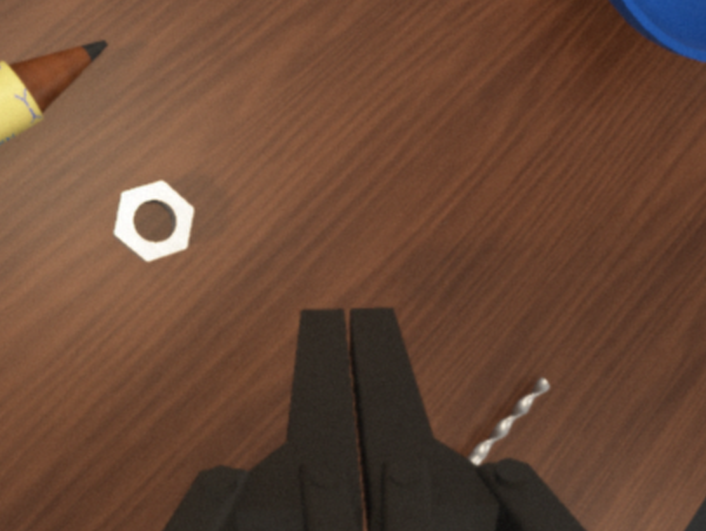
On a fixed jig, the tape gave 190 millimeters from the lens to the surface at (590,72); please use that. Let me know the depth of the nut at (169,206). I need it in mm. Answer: Depth: 135 millimeters.
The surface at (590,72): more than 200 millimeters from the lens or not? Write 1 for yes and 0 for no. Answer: 0
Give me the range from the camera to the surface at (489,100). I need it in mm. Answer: The camera is 176 millimeters from the surface at (489,100).
